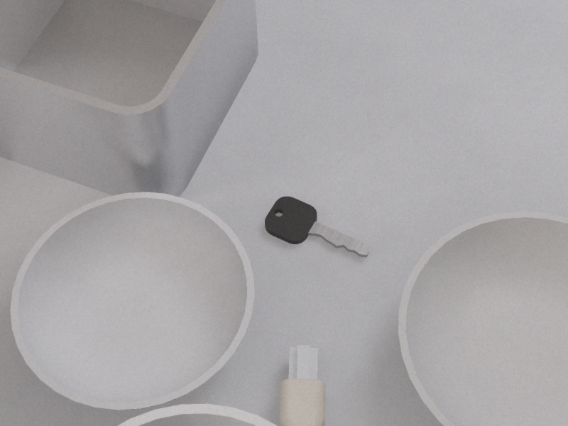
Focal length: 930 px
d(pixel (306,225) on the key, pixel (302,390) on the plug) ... 8.4 cm
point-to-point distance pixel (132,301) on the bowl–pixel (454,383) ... 14 cm
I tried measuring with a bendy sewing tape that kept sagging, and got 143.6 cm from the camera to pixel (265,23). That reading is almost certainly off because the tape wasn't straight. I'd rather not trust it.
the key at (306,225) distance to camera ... 42.1 cm
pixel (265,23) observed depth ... 49.2 cm
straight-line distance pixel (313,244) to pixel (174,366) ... 8.4 cm
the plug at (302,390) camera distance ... 36.8 cm
